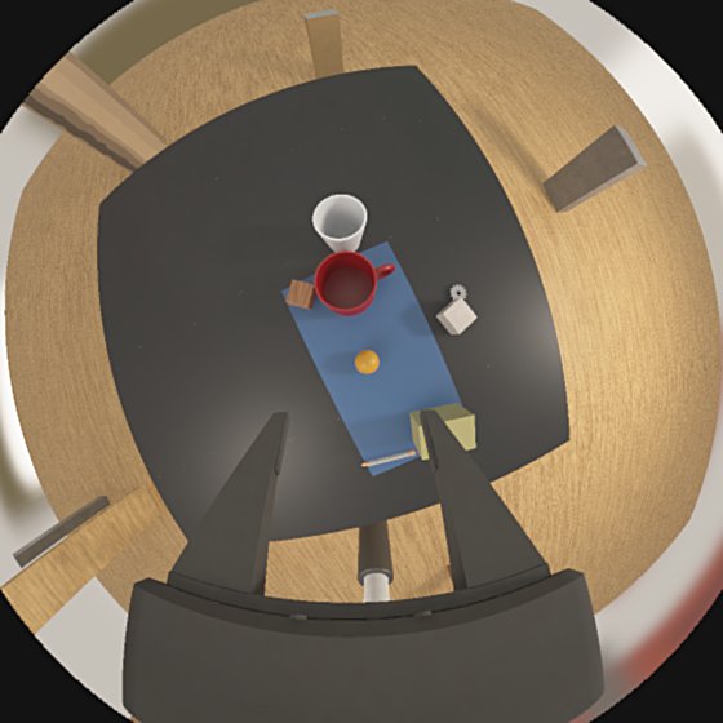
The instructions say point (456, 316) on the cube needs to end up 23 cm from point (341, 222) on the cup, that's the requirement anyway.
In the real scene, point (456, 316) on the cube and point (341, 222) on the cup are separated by 26 cm, point to point.
